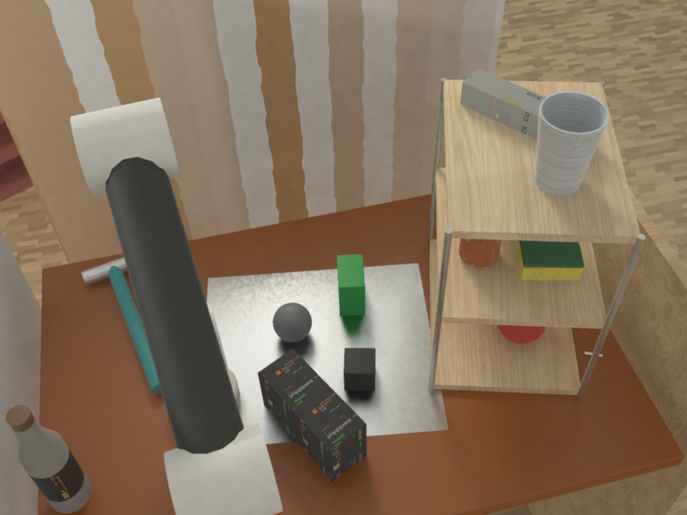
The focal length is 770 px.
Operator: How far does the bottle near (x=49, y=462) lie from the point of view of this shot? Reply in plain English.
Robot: About 102.2 cm.
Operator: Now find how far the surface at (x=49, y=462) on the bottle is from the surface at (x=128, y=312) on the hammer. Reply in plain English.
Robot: roughly 35.9 cm
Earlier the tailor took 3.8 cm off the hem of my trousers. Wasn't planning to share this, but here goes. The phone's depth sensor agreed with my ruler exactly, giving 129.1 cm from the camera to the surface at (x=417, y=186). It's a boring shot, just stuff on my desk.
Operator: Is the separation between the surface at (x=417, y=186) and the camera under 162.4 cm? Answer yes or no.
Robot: Yes
